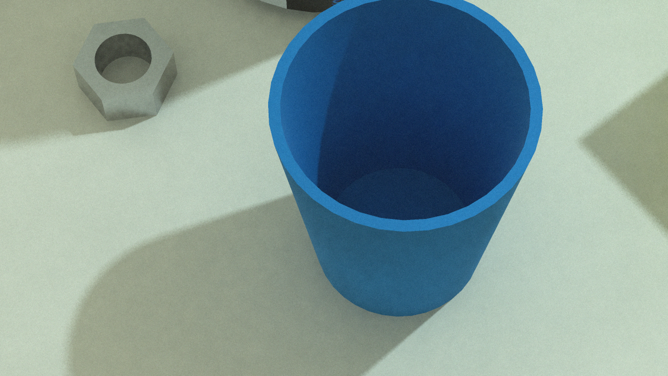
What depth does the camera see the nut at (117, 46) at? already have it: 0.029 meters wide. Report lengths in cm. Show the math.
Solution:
Actual size ~ 2.9 cm (from the question)
Endpoints: (75, 75), (175, 63)
Size in pixels = sqrt((175 - 75)**2 + (75 - 63)**2) = 101 px
Focal length ~ 1870 px
Distance from the camera = focal length * actual size / size in pixels = 1870 * 2.9 / 101 = 53.7 cm
